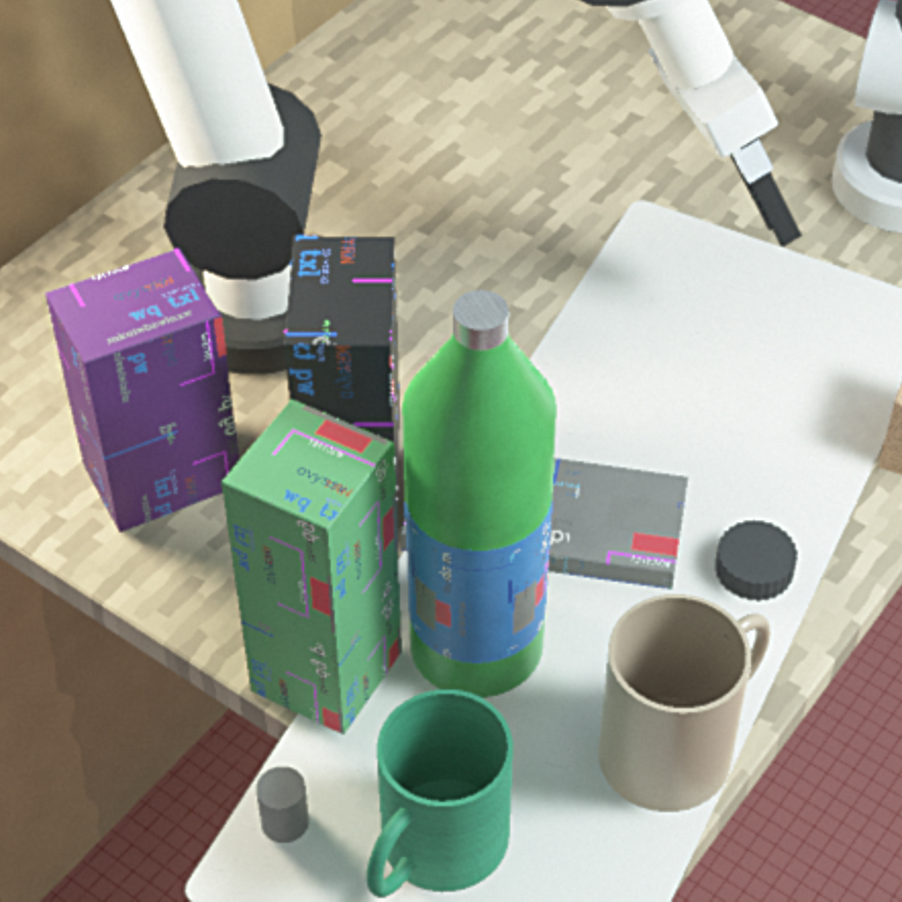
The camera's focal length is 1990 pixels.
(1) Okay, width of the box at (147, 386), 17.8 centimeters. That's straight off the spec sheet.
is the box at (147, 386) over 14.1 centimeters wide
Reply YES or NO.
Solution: YES
